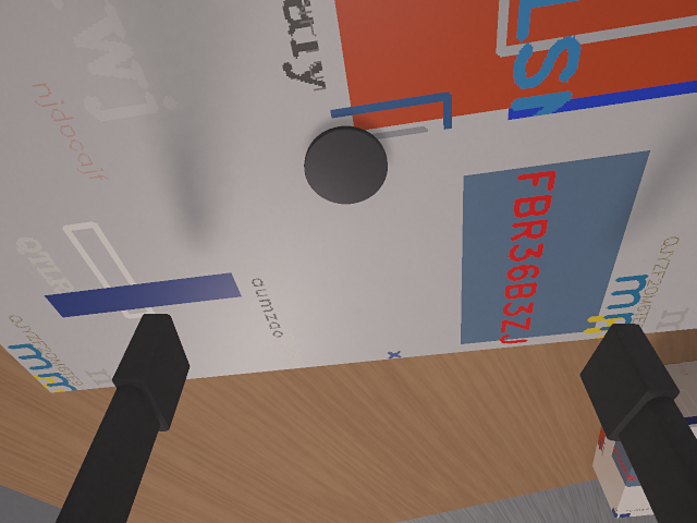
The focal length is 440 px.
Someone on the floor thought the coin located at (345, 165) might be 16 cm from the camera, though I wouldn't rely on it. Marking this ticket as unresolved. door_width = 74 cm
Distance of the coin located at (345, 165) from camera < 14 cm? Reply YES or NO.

YES

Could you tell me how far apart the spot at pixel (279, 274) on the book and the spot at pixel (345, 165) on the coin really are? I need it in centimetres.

3.9 cm

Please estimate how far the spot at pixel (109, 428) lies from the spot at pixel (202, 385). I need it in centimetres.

13.5 cm

